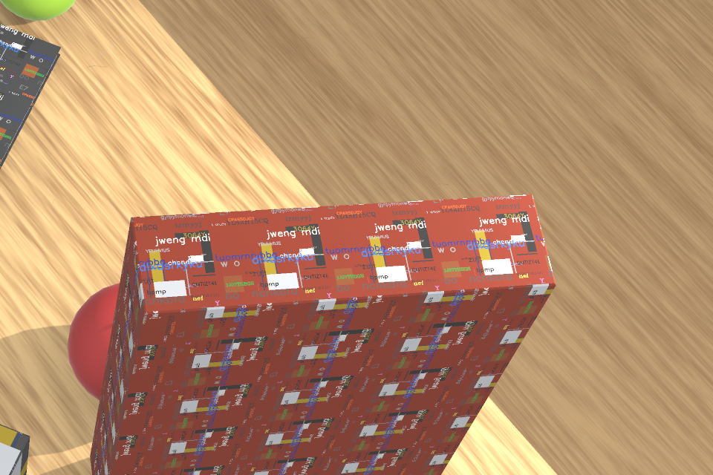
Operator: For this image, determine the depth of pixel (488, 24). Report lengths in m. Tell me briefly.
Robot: 2.504 meters from the camera.
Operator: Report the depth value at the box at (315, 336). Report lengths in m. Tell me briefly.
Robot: 0.86 meters from the camera.
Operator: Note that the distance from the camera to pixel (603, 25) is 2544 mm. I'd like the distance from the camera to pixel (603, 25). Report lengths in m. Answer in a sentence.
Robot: The camera is 2.544 meters from pixel (603, 25).
